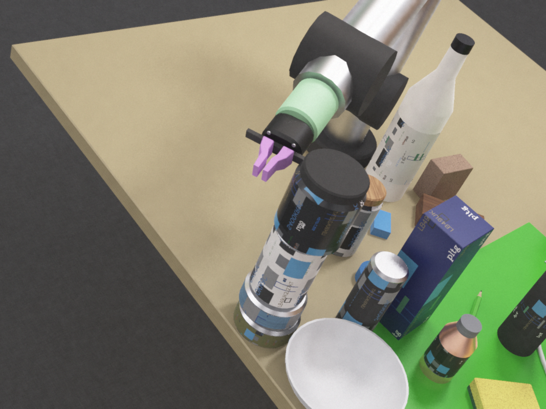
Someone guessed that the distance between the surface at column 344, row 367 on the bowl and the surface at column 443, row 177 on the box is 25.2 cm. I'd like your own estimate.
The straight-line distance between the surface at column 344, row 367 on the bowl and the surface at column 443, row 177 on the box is 42.3 cm.
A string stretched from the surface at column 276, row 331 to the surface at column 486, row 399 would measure 29.8 cm.
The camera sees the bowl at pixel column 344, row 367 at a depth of 109 cm.
